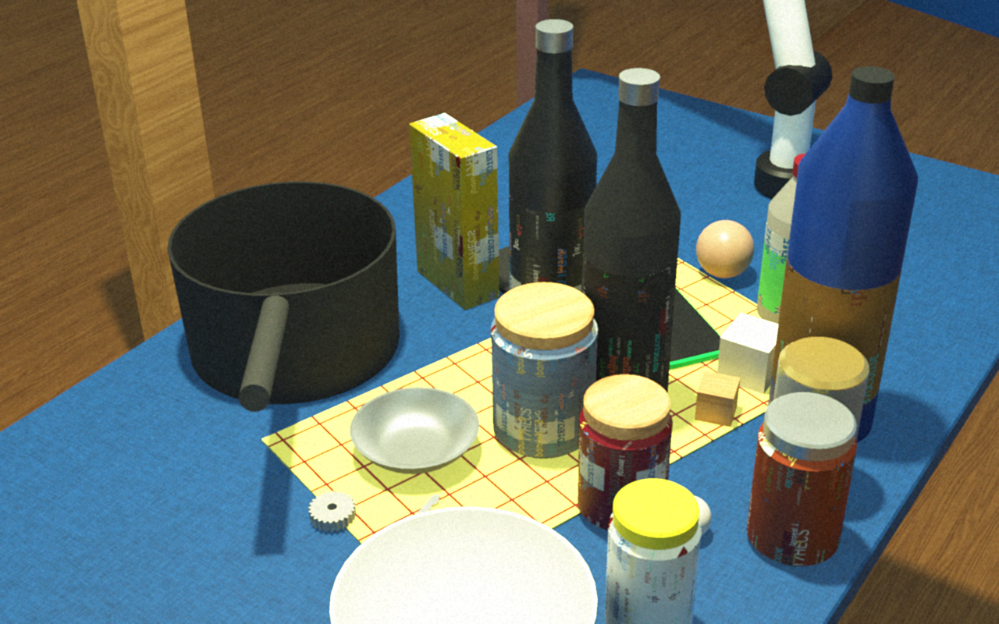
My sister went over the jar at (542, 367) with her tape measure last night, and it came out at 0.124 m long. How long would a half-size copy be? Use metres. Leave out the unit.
0.062
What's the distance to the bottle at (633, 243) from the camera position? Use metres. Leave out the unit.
0.87
